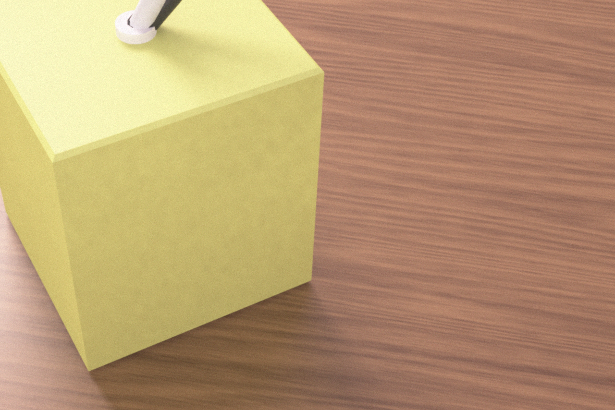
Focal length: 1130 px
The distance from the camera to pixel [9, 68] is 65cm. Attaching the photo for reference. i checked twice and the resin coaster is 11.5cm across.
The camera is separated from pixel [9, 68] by 65cm.
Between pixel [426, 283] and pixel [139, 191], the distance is 24.6cm.
